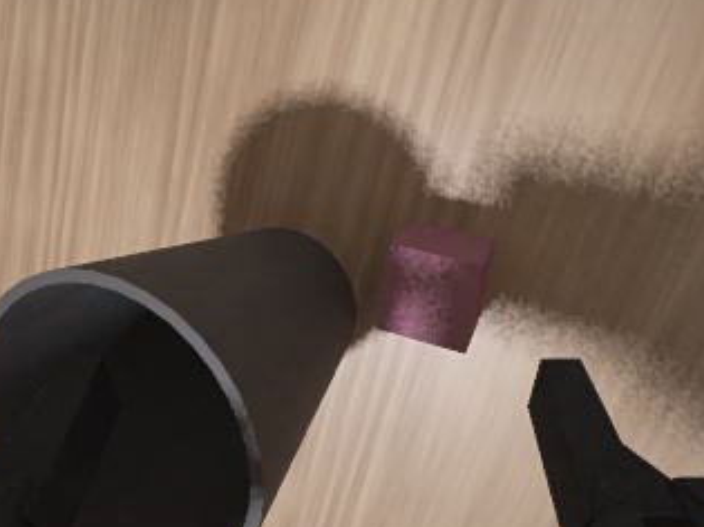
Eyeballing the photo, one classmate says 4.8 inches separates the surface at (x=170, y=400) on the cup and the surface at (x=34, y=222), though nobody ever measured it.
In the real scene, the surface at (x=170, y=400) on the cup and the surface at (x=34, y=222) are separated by 4.3 inches, point to point.
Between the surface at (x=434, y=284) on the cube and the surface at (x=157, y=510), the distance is 3.8 inches.
